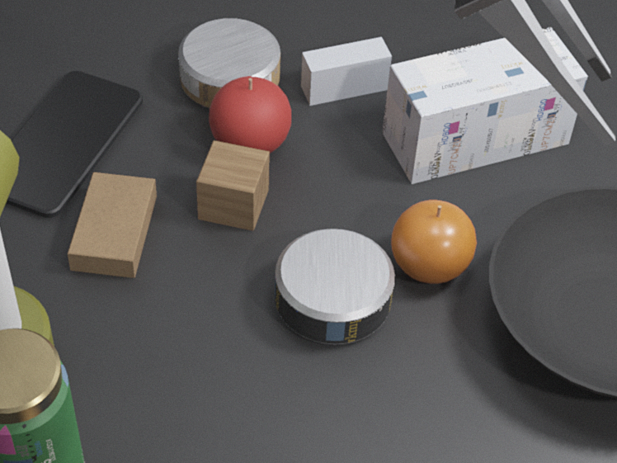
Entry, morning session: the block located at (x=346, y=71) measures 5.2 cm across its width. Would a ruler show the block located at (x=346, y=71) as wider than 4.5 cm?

yes

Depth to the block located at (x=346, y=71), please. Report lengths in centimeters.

123.7 cm

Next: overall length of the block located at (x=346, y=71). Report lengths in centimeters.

8.9 cm

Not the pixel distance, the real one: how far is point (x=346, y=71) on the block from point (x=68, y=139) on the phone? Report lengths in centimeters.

27.8 cm

